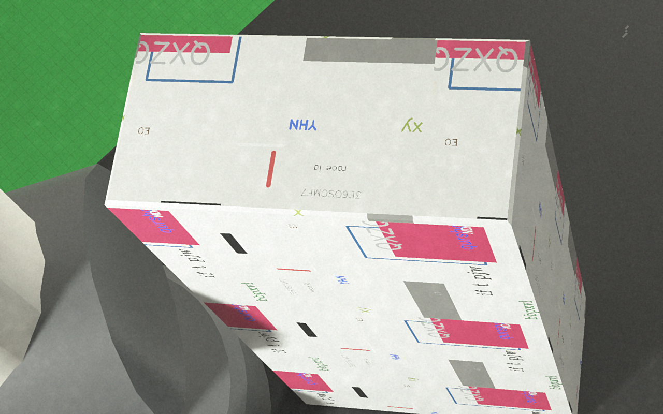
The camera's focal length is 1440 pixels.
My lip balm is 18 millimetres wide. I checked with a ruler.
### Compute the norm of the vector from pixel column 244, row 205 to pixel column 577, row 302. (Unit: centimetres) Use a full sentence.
Pixel column 244, row 205 and pixel column 577, row 302 are 15.9 centimeters apart.

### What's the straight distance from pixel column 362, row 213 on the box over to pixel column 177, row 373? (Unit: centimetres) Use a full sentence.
Between pixel column 362, row 213 on the box and pixel column 177, row 373, the distance is 12 centimeters.

